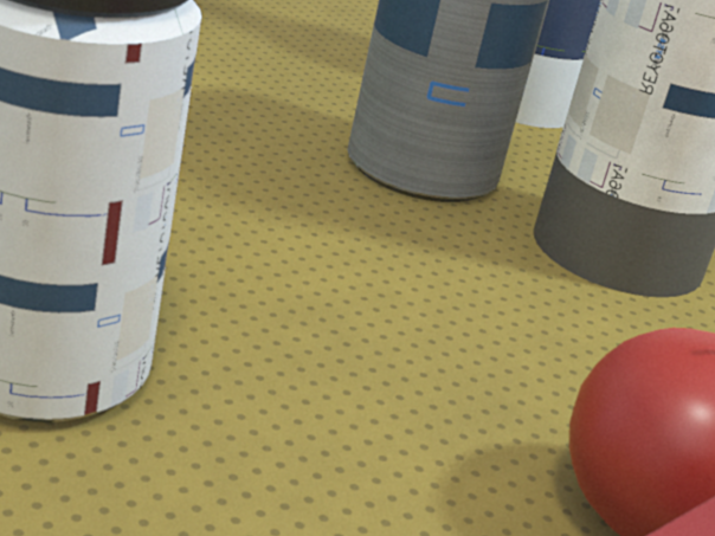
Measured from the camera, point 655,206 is 48.5 centimetres away.
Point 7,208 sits 31.5 centimetres from the camera.
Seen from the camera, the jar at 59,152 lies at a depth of 30.6 centimetres.
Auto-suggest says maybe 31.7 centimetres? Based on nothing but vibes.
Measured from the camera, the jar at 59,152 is 30.6 centimetres away.
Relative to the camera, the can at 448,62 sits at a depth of 51 centimetres.
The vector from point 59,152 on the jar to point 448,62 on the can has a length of 24.1 centimetres.
